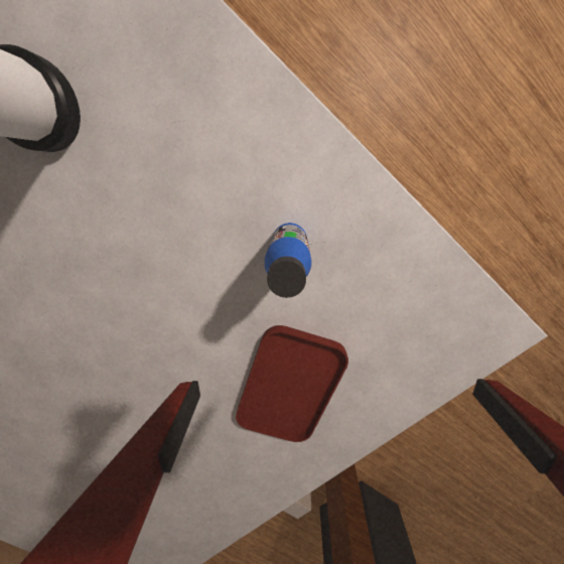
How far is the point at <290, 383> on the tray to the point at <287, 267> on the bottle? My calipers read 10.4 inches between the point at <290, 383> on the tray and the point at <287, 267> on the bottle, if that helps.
10.4 inches
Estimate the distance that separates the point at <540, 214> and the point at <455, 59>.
29.4 inches
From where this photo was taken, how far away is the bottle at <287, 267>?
7.7 inches
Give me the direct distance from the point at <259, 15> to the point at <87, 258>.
44.7 inches
